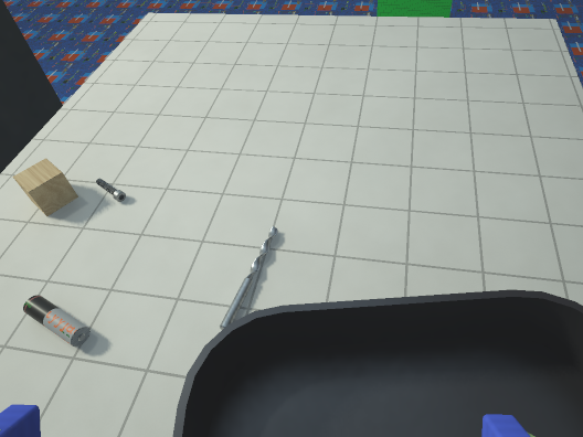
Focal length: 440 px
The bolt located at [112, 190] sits 38 centimeters from the camera.
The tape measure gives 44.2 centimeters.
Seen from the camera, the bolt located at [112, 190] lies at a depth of 44.2 centimeters.
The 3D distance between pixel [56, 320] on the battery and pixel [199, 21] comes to 53.1 centimeters.
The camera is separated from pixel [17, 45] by 83.1 centimeters.
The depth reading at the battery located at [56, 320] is 33.8 centimeters.
